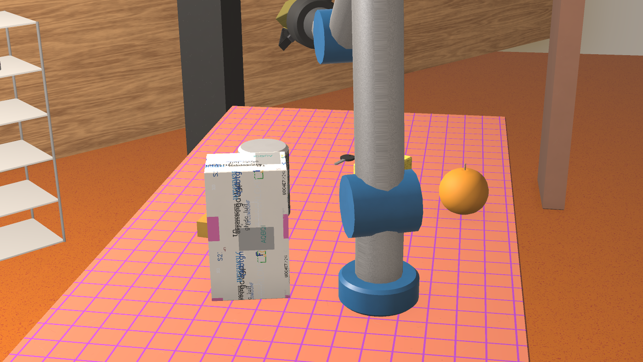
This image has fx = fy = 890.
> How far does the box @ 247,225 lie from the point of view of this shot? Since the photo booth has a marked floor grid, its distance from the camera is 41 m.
I think there's been a mix-up: it looks like 41.3 inches, not 41 m.
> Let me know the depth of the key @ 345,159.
Maybe 60.7 inches.
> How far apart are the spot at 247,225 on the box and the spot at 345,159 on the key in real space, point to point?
My estimate is 20.4 inches.
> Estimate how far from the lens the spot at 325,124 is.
It's 68.5 inches away.
